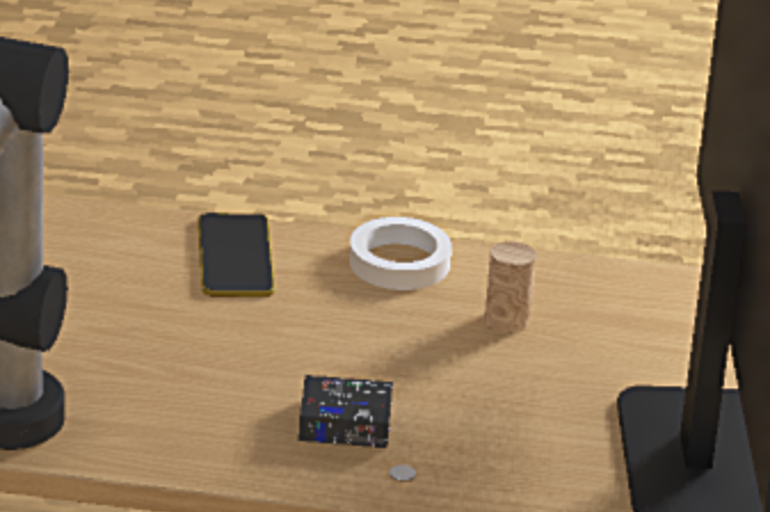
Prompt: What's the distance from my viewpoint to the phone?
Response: 11.5 ft

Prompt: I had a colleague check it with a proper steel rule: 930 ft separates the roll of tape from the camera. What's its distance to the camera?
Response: I think there's been a mix-up: it looks like 11.6 ft, not 930 ft.

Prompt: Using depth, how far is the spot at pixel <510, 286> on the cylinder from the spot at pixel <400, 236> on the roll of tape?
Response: 0.6 ft

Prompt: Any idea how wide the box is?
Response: 0.3 ft

